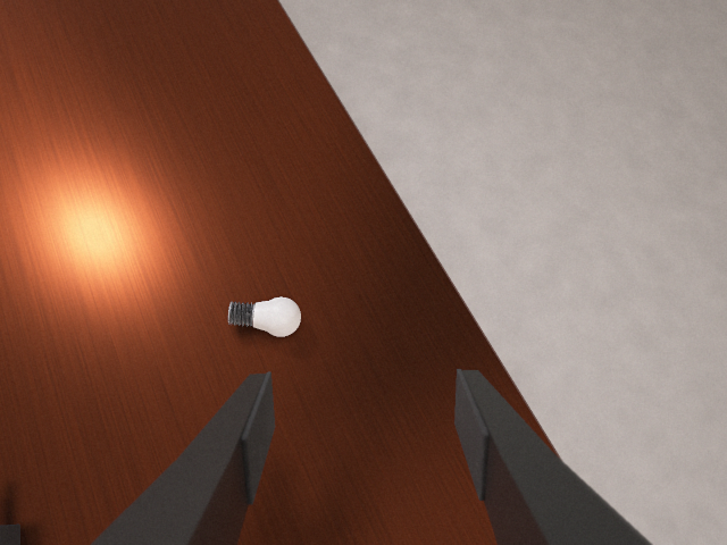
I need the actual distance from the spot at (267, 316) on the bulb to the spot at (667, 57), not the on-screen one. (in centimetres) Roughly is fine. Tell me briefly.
Around 163 cm.
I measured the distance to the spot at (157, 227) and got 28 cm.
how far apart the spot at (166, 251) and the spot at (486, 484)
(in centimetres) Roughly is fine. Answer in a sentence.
I get 22 cm.
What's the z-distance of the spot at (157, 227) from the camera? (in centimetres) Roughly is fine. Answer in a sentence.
I'll go with the given 28 cm.
